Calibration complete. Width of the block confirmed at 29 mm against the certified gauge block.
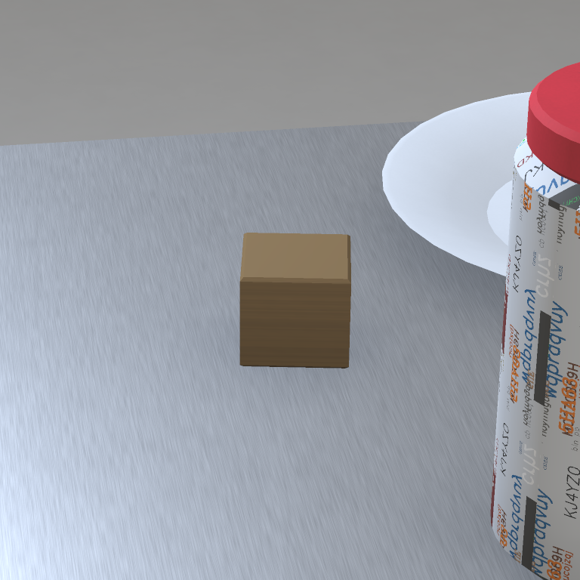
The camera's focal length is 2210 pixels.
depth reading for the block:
583 mm.
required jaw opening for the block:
29 mm.
